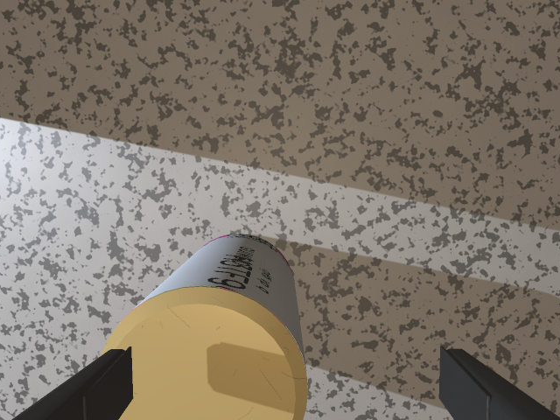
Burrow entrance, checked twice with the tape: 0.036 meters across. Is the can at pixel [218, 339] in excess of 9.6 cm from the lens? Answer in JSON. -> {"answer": true}
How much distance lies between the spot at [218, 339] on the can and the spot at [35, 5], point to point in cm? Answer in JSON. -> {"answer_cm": 22.5}
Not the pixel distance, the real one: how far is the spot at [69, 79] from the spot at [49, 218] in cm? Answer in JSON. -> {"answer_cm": 8.2}
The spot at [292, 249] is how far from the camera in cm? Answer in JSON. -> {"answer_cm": 24}
